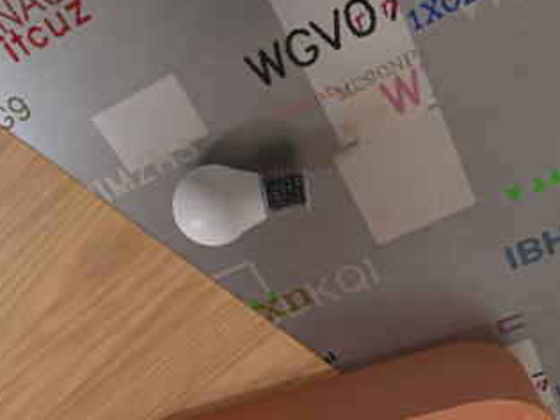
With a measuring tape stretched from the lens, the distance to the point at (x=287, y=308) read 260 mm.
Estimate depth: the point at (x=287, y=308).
260 mm
